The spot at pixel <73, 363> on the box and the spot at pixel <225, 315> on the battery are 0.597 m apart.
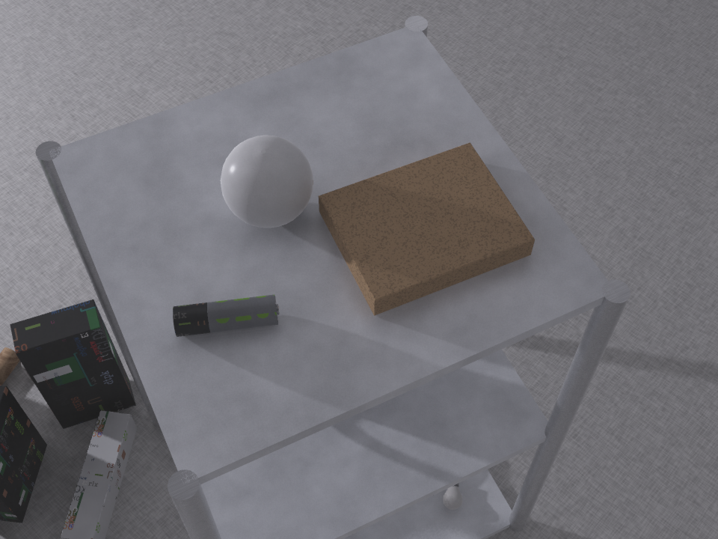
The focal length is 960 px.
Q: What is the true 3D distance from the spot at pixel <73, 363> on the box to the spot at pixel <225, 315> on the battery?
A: 0.597 m
